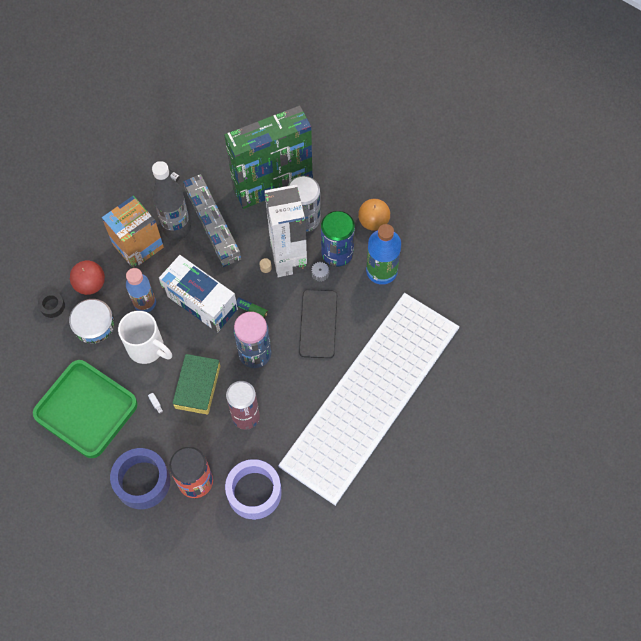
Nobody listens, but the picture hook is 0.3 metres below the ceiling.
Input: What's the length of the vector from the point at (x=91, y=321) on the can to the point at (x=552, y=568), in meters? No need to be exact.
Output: 1 metre.
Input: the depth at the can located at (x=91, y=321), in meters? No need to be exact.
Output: 2.1 metres.
